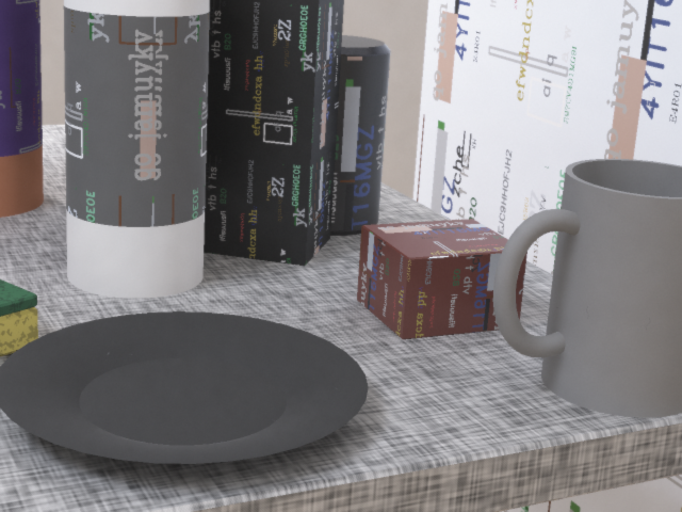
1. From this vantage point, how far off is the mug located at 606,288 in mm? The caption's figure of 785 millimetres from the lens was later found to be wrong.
520
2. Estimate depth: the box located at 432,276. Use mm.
600
